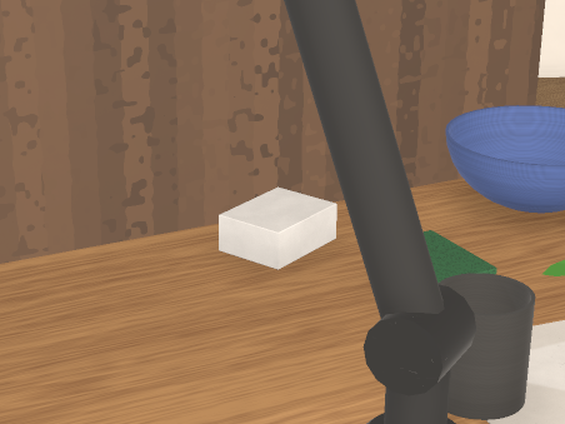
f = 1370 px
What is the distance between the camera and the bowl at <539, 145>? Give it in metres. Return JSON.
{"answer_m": 1.539}

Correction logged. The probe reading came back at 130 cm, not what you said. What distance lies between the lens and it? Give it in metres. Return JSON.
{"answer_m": 1.3}

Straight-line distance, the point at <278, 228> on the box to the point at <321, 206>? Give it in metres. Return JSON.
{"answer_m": 0.059}

